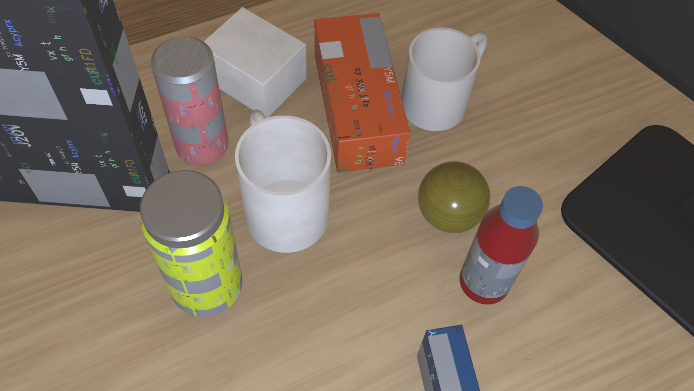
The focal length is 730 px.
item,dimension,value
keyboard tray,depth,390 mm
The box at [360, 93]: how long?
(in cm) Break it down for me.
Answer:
Distance from the camera ≈ 74.0 cm
Edge pixels: (347, 16), (376, 167)
Size in the image = √((376 - 347)² + (167 - 16)²) = 154 px
True size = distance from the camera × size in the image / focal length = 74.0 × 154 / 730 = 15.6 cm
